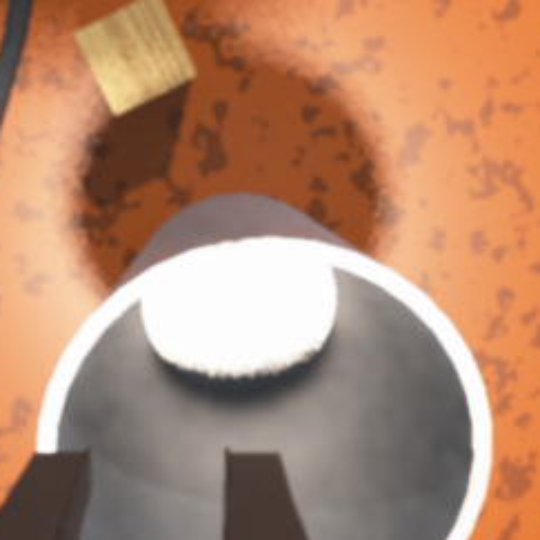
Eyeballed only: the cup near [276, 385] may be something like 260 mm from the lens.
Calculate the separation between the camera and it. ~316 mm
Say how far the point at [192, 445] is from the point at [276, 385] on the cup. ~42 mm
